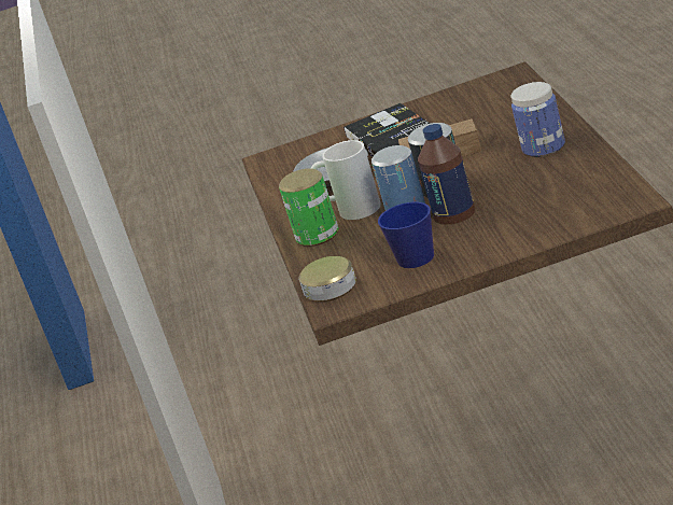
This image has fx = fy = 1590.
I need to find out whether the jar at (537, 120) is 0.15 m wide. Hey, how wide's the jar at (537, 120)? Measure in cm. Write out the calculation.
Depth ≈ 263.5 cm
Endpoints: (515, 124), (557, 114)
Size in the image = √((557 − 515)² + (124 − 114)²) = 43 px
Physical size = depth × size in the image / focal length = 263.5 × 43 / 1590 = 7.1 cm
